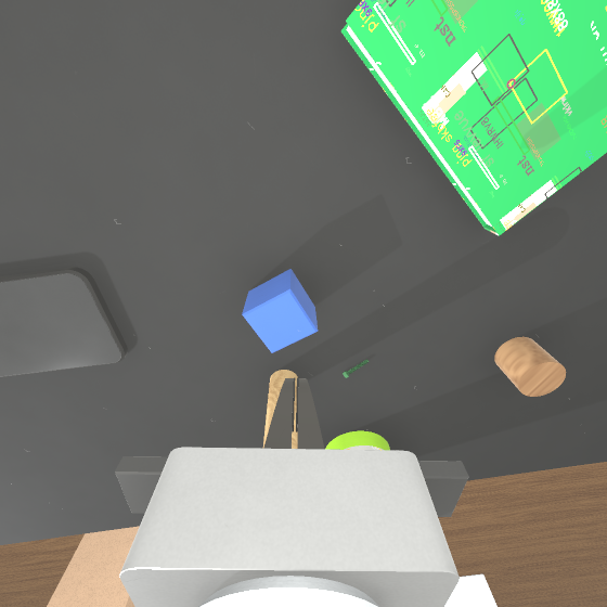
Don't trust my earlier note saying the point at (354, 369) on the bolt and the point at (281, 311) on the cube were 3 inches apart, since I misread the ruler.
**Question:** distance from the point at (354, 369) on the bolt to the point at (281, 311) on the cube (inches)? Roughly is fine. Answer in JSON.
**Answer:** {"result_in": 4}

